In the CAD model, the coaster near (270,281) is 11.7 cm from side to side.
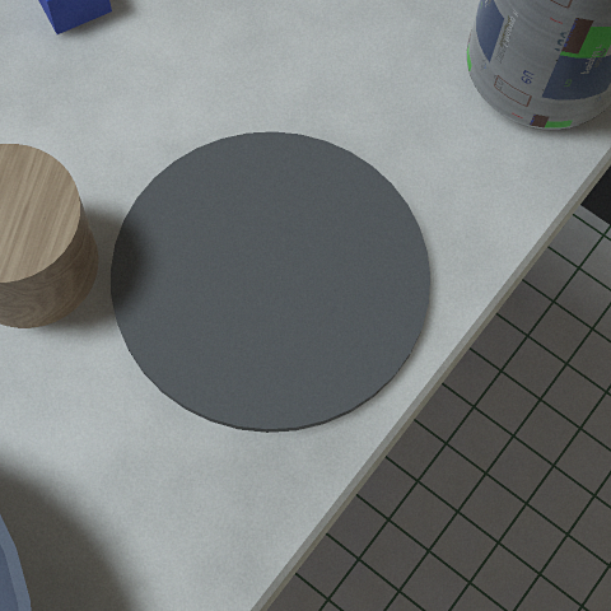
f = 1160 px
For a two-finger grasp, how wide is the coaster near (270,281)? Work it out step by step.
True span: about 11.7 cm (your figure)
Answer: 11.7 cm
